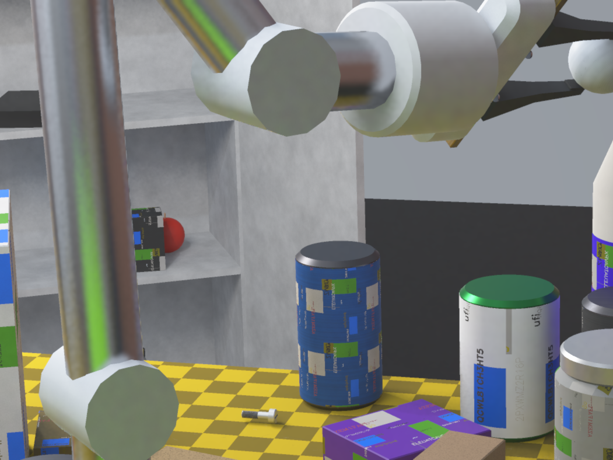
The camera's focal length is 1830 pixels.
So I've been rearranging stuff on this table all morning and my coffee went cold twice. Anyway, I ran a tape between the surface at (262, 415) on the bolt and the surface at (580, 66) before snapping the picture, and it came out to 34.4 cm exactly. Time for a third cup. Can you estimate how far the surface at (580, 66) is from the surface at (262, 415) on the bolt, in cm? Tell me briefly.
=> 34.4 cm
